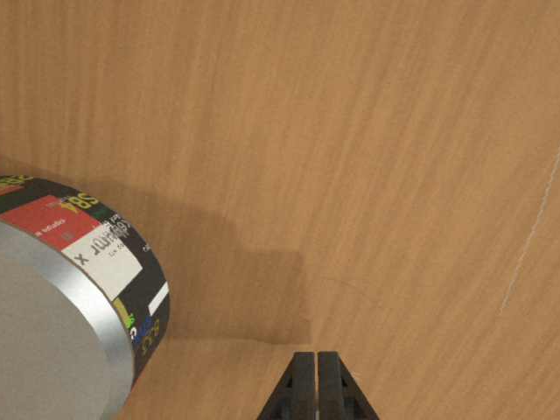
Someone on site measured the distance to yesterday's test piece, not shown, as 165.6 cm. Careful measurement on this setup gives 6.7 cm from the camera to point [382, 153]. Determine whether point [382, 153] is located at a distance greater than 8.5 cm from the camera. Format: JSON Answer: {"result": false}
